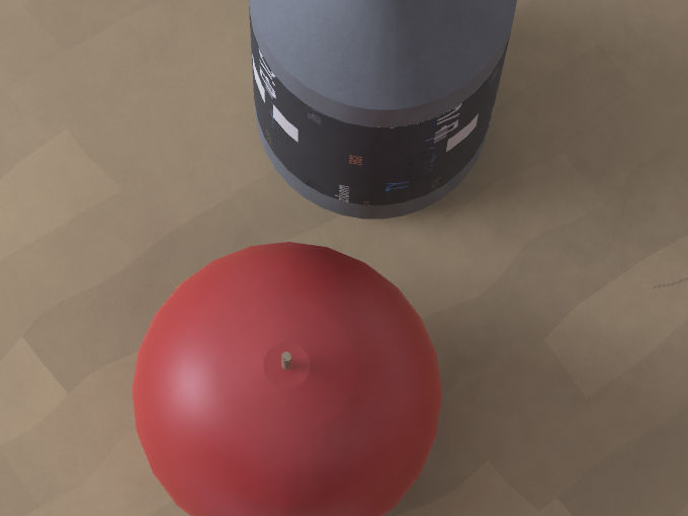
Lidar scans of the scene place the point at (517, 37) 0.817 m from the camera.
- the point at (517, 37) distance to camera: 0.817 m.
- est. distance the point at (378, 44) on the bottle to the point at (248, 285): 0.08 m.
